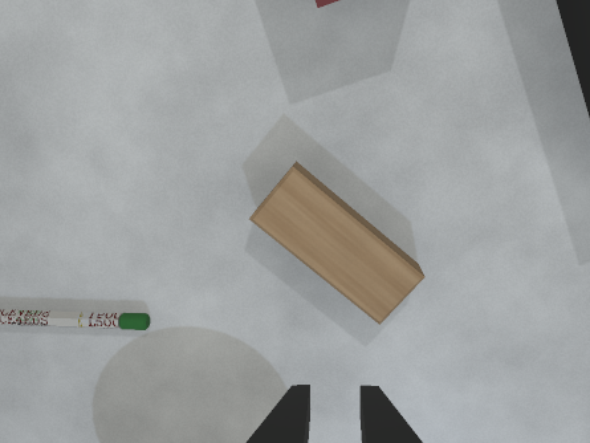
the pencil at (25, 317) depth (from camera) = 230 millimeters
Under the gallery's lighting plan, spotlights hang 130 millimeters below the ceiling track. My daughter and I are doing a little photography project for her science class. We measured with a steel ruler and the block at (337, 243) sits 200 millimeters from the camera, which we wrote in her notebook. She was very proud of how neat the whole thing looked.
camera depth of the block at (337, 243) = 200 millimeters
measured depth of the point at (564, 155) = 204 millimeters
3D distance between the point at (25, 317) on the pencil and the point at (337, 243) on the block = 145 millimeters
